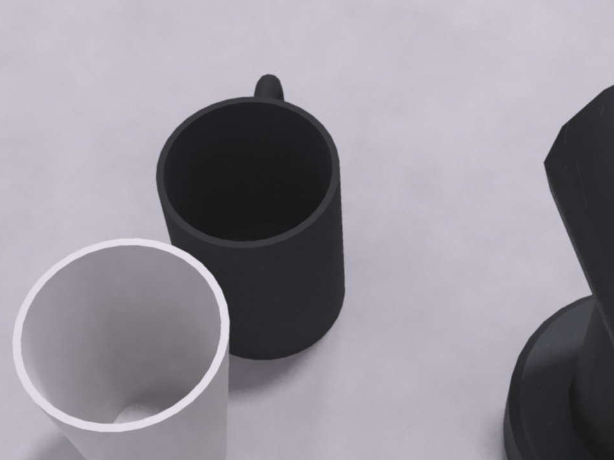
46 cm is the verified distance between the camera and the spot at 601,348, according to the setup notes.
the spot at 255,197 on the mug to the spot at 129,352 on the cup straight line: 10 cm.
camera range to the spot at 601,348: 46 cm.
